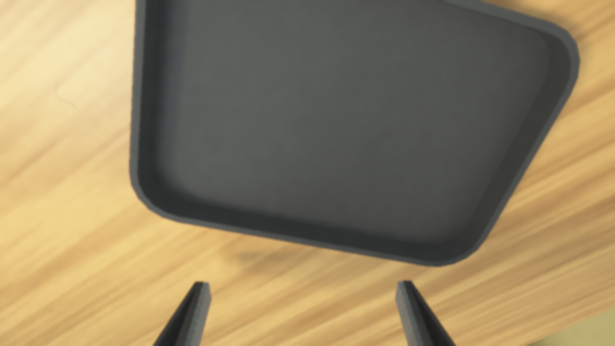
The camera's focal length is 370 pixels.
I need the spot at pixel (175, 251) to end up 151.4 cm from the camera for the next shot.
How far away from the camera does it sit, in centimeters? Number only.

13.4

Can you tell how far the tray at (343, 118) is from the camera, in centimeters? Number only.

11

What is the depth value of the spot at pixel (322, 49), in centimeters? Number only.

10.1

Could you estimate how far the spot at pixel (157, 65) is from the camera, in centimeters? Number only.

10.1

